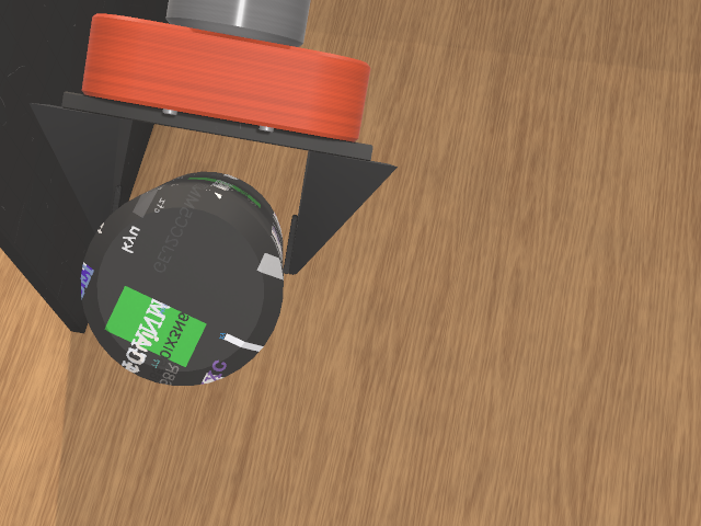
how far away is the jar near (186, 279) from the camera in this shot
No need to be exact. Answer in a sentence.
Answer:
Relative to the camera, the jar near (186, 279) sits at a depth of 34 centimetres.
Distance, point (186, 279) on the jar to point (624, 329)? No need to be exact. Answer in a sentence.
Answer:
Taking depth into account, point (186, 279) on the jar and point (624, 329) are 117 centimetres apart.
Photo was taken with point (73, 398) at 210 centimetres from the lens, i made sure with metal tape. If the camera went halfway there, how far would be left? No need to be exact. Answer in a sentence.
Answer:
That comes to 105 centimetres.
